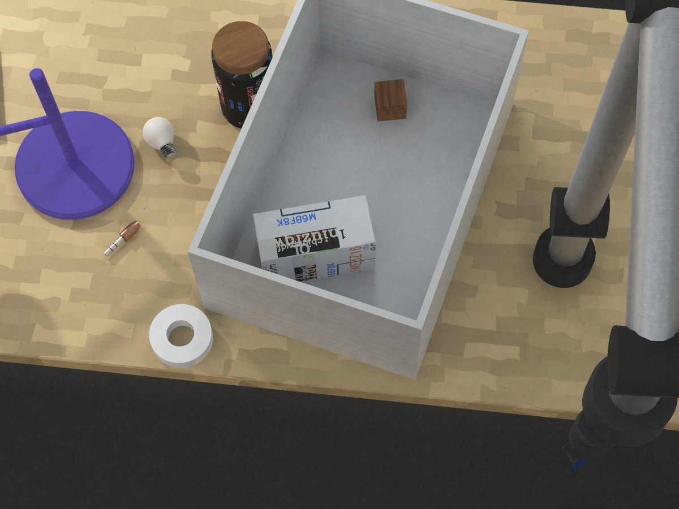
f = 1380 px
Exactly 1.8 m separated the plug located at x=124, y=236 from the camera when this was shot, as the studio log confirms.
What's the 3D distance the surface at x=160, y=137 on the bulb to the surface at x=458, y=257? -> 0.43 m
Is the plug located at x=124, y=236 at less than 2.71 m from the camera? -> yes
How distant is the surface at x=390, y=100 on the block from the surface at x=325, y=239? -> 0.24 m
